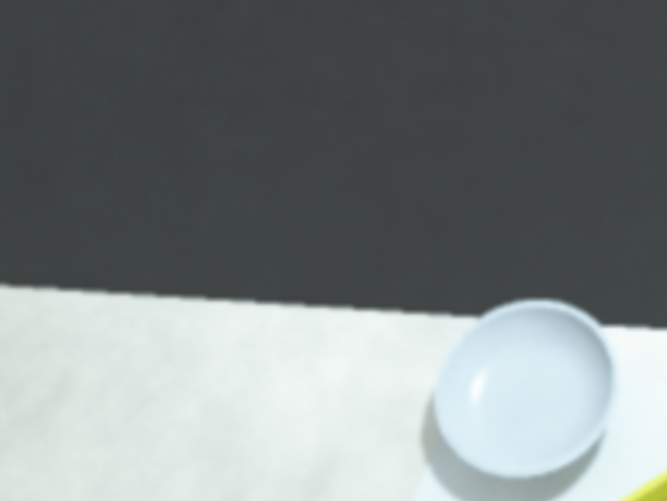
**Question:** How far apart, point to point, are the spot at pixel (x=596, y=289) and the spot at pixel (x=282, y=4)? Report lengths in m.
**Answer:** 1.373

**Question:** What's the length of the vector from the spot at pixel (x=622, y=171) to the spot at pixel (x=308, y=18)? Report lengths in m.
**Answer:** 1.091

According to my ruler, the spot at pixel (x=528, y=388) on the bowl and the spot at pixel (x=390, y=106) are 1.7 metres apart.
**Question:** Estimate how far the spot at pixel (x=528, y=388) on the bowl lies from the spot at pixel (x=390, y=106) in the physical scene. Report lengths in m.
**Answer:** 1.7

